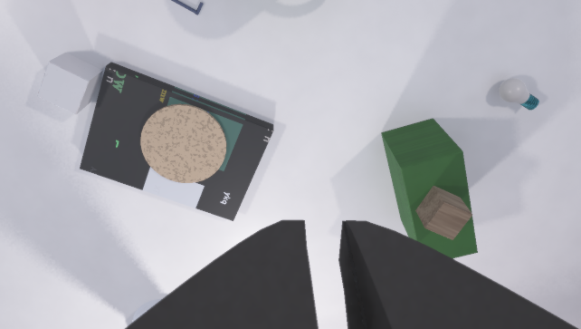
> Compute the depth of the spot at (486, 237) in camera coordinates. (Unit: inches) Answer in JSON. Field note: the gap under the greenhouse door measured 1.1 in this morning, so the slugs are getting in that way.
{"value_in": 22.1}
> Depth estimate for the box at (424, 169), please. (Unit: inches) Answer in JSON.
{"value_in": 16.4}
